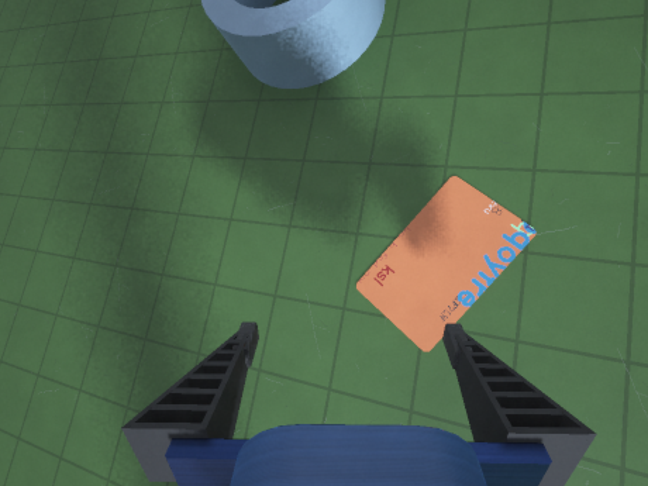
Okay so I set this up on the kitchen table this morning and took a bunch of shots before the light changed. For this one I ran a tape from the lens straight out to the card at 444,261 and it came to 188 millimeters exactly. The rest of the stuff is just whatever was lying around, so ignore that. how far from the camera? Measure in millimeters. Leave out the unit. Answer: 188
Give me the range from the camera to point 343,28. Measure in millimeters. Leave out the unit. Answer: 213
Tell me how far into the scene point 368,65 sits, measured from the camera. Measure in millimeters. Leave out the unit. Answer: 234
